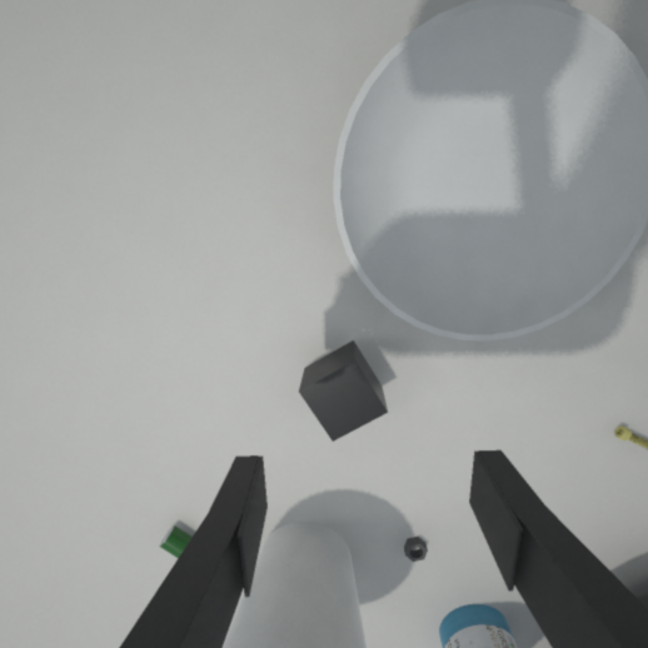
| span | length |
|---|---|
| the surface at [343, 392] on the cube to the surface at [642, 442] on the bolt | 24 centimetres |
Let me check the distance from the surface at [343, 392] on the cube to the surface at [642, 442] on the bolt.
24 centimetres
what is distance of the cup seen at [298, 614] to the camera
Approximately 25.7 centimetres
